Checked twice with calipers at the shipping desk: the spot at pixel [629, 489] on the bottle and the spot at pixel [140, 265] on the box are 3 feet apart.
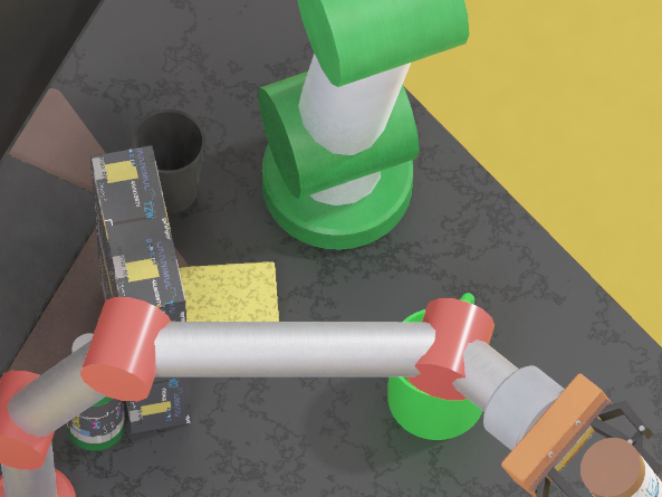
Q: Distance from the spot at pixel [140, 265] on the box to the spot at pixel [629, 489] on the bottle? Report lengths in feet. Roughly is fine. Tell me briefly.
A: 3 feet, going by the figure you gave.
